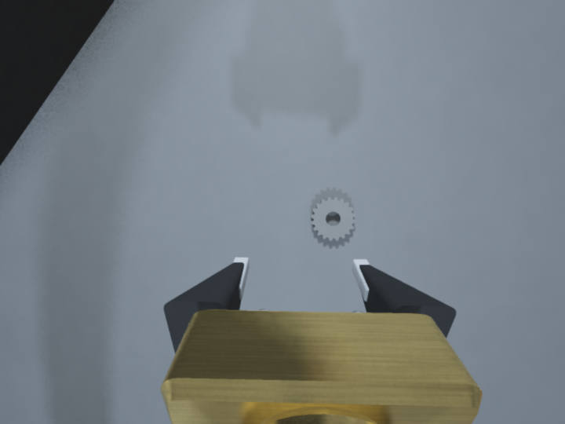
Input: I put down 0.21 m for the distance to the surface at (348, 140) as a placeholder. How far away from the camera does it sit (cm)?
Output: 23.1 centimetres
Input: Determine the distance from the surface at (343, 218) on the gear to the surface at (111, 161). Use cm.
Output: 25.1 centimetres
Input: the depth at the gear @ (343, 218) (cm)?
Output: 22.7 centimetres
